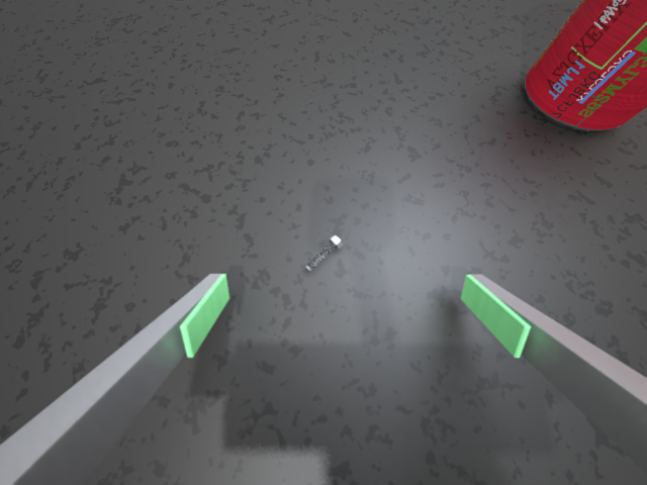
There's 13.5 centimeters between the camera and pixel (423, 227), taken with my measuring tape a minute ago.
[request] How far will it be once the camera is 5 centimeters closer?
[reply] 8.5 centimeters.
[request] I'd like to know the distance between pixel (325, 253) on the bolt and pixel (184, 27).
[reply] 23 centimeters.
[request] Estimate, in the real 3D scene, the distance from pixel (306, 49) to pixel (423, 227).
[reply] 16.8 centimeters.
